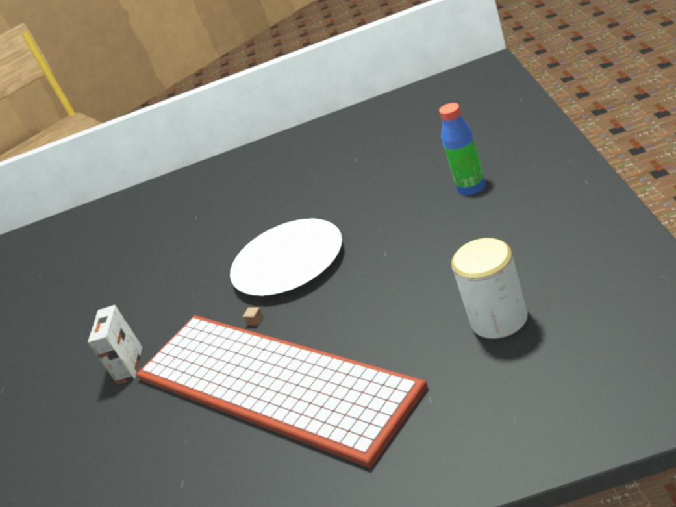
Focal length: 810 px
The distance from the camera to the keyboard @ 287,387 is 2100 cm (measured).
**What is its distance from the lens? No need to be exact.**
It looks closer to 105 cm, so I'd double-check that 2100 cm.

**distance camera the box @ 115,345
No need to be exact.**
approx. 117 cm

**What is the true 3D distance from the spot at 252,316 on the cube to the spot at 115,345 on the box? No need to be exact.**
approx. 20 cm

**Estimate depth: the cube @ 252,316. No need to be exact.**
approx. 119 cm

